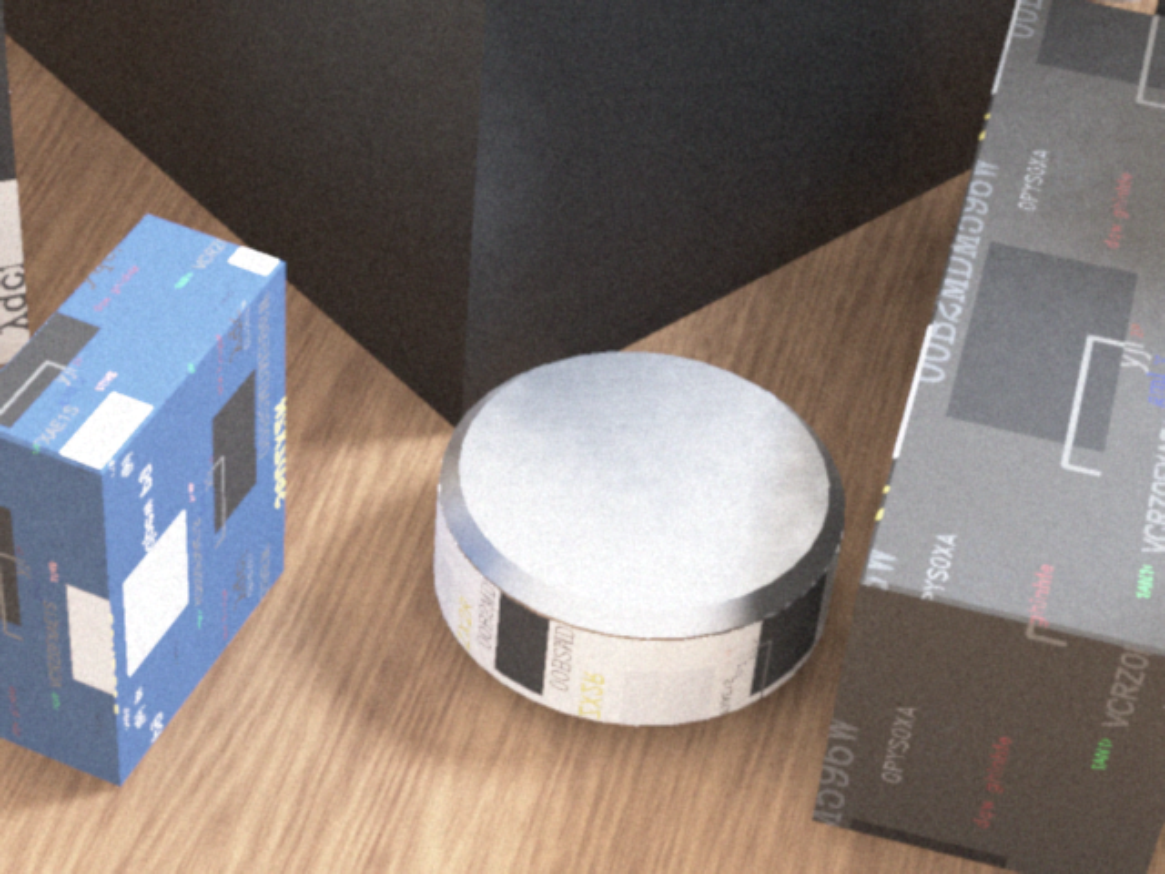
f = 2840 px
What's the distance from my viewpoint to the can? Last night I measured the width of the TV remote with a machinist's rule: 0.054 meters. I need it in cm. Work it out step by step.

Actual span ≈ 8.2 cm
Edges: (438, 517), (836, 562)
Apparent span = sqrt((836 - 438)^2 + (562 - 517)^2) = 401 px
Depth = focal length * actual span / apparent span = 2840 * 8.2 / 401 = 58.1 cm
